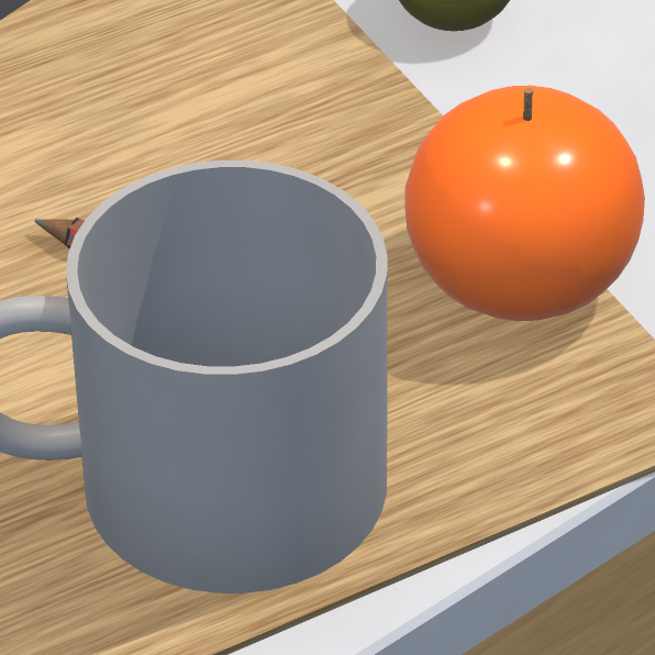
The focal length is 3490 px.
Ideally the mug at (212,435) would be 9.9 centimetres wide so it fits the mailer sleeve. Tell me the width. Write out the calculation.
Depth ~ 95.7 cm
Edges: (72, 242), (384, 498)
Apparent span = sqrt((384 - 72)**2 + (498 - 242)**2) = 404 px
Physical span = depth * apparent span / focal length = 95.7 * 404 / 3490 = 11.1 cm
